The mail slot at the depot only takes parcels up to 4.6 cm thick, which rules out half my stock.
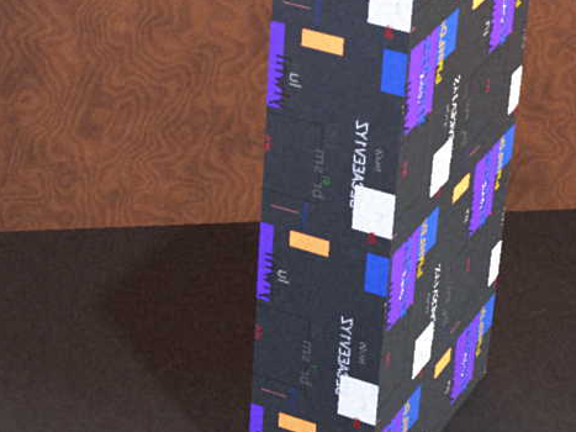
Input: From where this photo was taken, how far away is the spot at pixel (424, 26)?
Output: 50 cm.
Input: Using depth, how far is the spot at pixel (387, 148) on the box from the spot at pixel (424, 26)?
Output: 3.1 cm.
